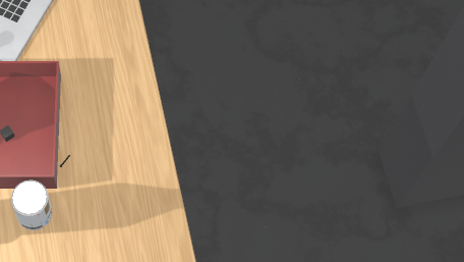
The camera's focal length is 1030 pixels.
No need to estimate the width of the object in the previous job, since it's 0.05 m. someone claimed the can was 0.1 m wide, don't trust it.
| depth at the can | 2.05 m |
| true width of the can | 0.07 m |
